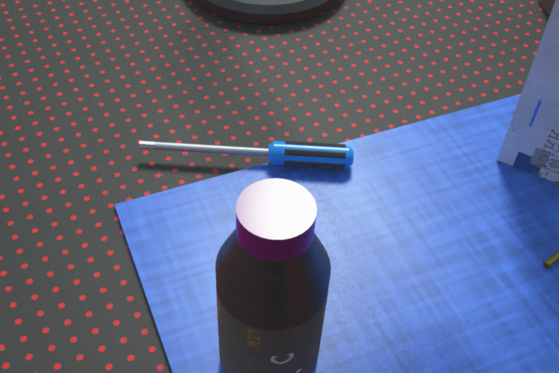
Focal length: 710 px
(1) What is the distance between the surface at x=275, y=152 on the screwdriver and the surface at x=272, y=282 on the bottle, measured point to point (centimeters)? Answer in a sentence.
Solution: I'd say 17.2 cm.
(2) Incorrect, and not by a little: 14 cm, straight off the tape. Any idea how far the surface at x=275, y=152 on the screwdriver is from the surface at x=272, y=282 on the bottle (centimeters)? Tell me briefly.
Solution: Straight line: 14 cm.
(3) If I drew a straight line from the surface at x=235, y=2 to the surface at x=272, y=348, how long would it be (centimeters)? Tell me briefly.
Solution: Straight line: 26.1 cm.
